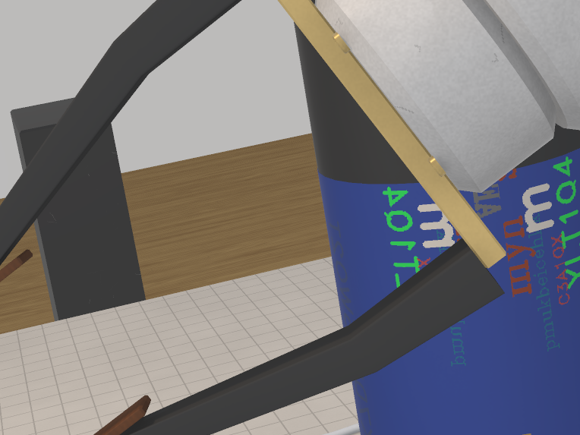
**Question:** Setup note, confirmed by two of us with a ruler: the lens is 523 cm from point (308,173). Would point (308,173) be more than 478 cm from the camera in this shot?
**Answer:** Yes

